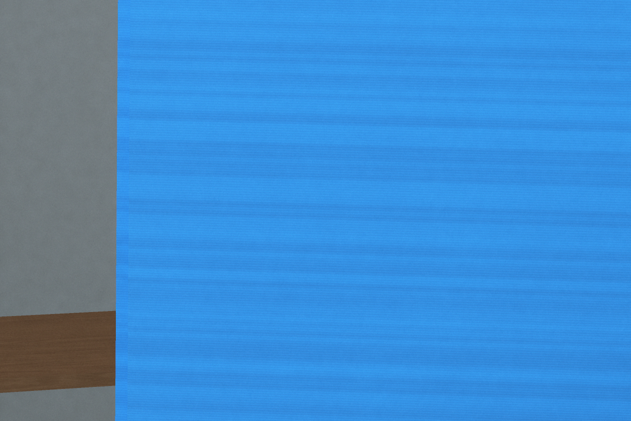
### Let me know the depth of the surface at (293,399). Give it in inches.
22.3 inches

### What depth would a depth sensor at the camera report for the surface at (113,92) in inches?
167.8 inches

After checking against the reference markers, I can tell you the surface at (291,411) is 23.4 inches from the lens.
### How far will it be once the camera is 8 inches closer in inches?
15.4 inches

